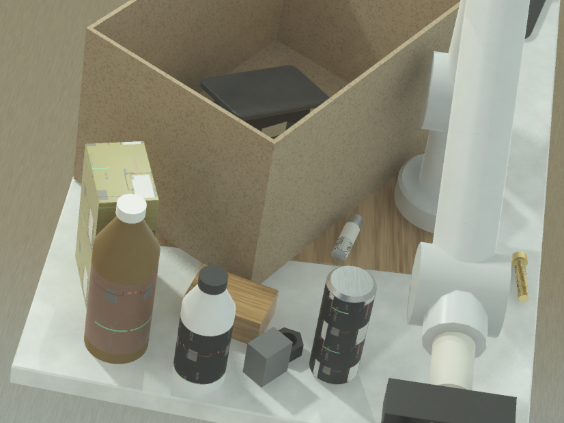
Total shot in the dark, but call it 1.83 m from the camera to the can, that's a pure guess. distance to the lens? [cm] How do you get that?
True size ≈ 5.3 cm
Endpoints: (317, 320), (367, 330)
Apparent size = sqrt((367 - 317)^2 + (330 - 320)^2) = 51 px
Focal length ≈ 2130 px
Depth = focal length * true size / apparent size = 2130 * 5.3 / 51 = 221.4 cm
